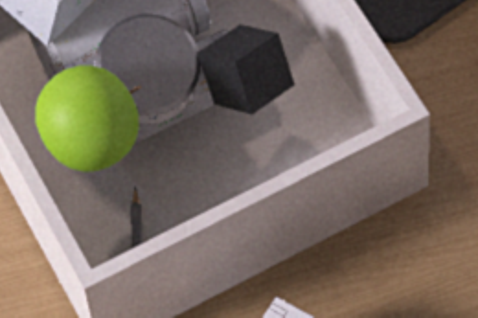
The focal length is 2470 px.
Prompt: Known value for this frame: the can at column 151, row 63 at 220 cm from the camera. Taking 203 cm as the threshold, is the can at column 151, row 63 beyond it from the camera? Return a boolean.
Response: true

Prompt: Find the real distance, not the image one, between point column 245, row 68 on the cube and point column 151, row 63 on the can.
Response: It comes to 9 cm.

